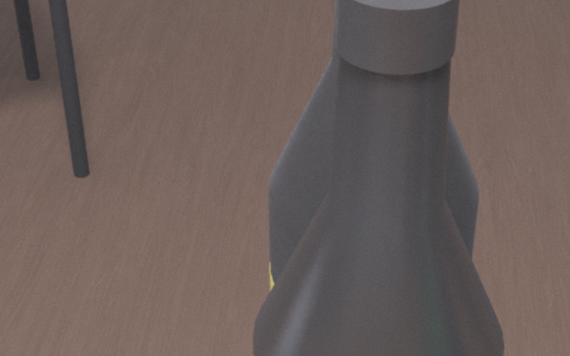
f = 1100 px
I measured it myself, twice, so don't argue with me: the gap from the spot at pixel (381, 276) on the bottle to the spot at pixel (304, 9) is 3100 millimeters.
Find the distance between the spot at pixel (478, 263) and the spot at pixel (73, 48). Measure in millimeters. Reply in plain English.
Straight-line distance, the spot at pixel (478, 263) to the spot at pixel (73, 48): 1441 millimeters.
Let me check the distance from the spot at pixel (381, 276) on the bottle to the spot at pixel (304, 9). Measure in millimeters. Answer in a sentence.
Taking depth into account, the spot at pixel (381, 276) on the bottle and the spot at pixel (304, 9) are 3100 millimeters apart.
